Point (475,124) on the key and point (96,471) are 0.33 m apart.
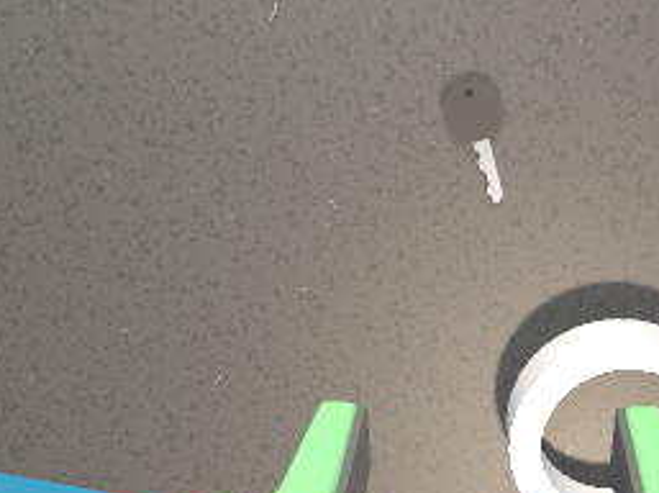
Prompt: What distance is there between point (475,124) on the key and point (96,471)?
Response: 0.33 m.

